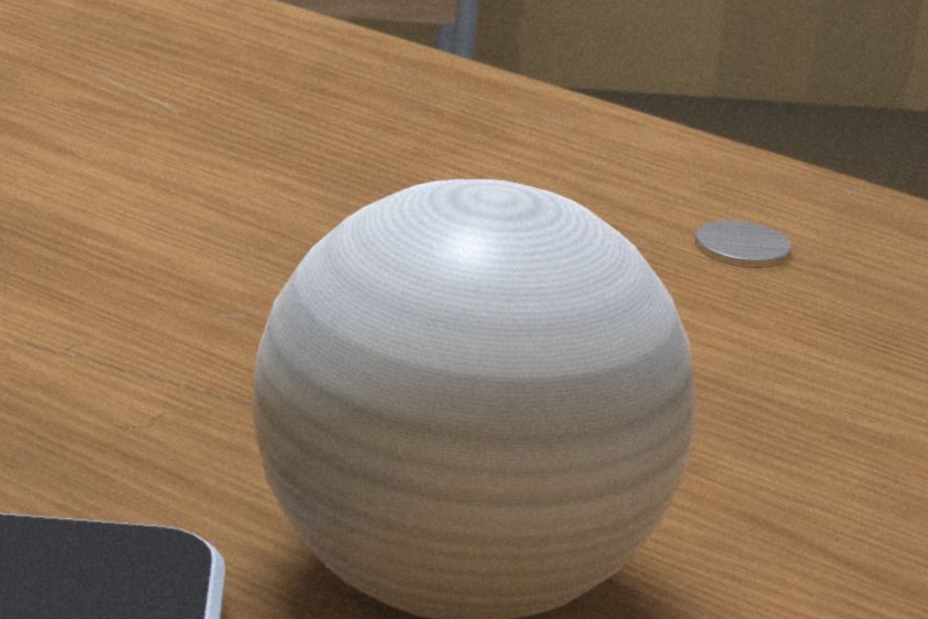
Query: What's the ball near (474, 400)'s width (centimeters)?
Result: I'd put it at 6.3 centimetres.
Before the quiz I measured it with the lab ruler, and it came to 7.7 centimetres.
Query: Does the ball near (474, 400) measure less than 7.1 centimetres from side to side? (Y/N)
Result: N
